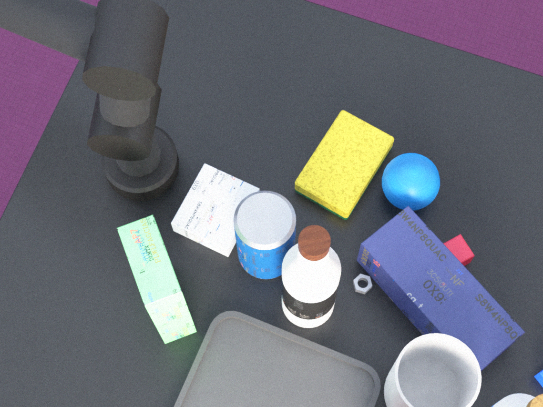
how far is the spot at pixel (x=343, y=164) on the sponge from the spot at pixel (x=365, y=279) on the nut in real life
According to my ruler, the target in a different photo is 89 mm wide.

137 mm

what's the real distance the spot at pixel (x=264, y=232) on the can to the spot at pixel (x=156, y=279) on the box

134 mm

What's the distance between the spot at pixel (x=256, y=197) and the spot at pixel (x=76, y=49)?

252 mm

